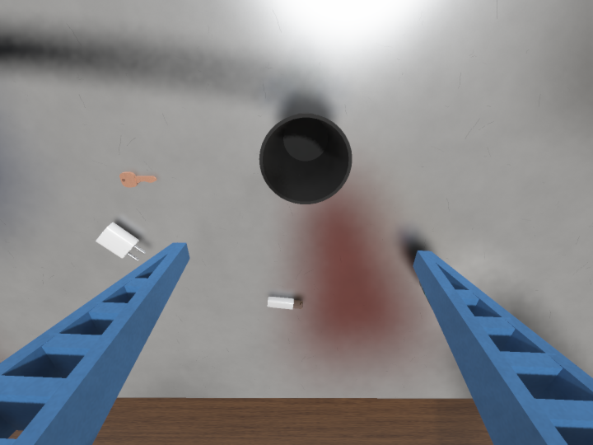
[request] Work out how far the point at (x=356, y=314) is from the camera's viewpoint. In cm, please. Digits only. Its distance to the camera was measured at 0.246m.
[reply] 24.6
